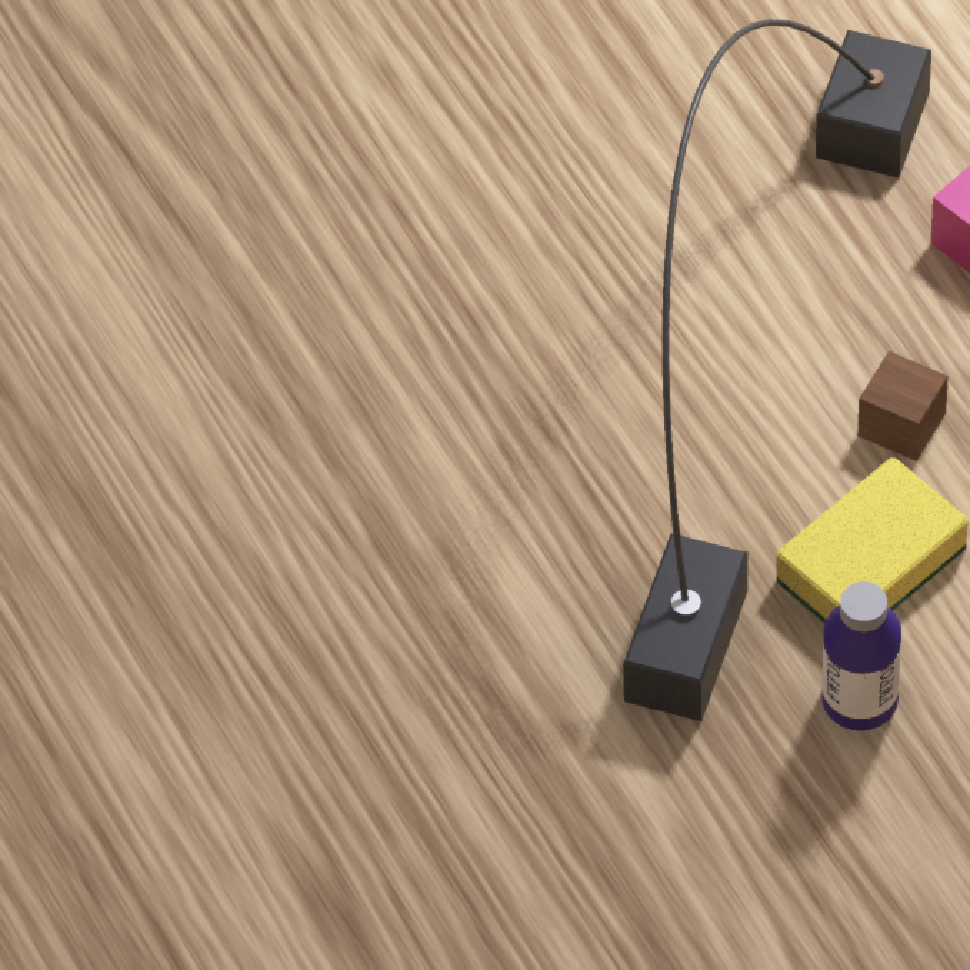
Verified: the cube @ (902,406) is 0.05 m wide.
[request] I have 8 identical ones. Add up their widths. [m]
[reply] 0.4 m.
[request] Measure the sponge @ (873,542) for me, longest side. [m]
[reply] Roughly 0.11 m.
